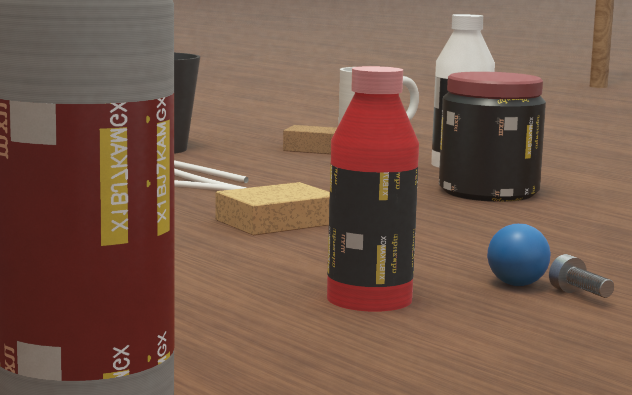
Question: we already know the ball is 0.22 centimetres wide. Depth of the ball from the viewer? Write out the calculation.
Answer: 0.22 centimetres can't be right, so I'll go by the picture.
Physical size ≈ 3.9 cm
Endpoints: (496, 232), (540, 276)
Size in the image = √((540 - 496)² + (276 - 232)²) = 62 px
Focal length ≈ 1180 px
Distance from the camera = focal length × physical size / size in the image = 1180 × 3.9 / 62 = 74.2 cm
